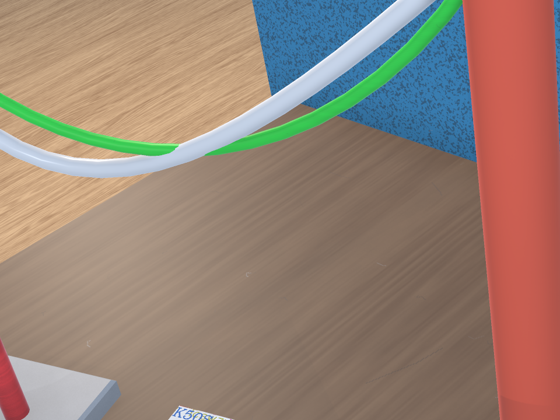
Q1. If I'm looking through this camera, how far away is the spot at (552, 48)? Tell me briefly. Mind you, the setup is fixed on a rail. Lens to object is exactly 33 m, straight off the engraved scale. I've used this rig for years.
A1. I think there's been a mix-up: it looks like 33.1 cm, not 33 m.

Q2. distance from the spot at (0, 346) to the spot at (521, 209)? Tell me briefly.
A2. 33.3 cm

